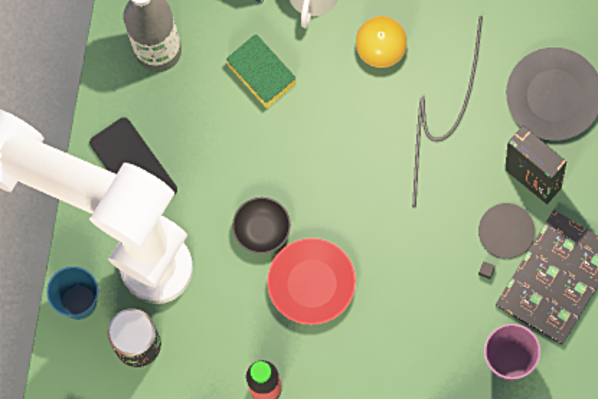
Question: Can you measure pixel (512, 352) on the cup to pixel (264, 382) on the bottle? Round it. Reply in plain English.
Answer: The segment joining pixel (512, 352) on the cup and pixel (264, 382) on the bottle has a length of 0.4 m.

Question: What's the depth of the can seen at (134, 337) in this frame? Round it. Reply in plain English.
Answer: The z-distance from the camera to the can seen at (134, 337) is 4.4 m.

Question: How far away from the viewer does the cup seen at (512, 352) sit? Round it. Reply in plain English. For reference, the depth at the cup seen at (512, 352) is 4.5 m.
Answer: The distance between the lens and the cup seen at (512, 352) is 4.5 m.

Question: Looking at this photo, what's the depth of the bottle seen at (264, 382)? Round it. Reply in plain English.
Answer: Along the camera's viewing axis, the bottle seen at (264, 382) is 4.4 m out.

